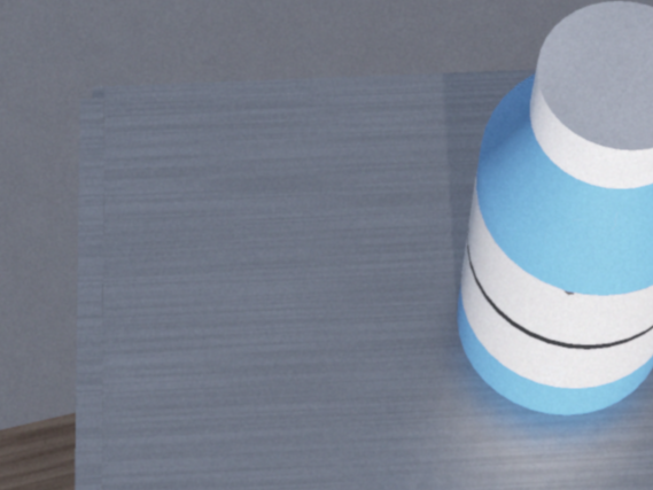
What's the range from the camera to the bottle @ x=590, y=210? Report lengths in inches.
12.7 inches
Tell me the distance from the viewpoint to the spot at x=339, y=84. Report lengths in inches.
16.9 inches
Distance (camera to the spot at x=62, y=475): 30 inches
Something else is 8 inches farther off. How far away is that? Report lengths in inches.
38 inches
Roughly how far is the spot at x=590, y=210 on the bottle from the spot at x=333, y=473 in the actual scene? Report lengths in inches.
3.6 inches
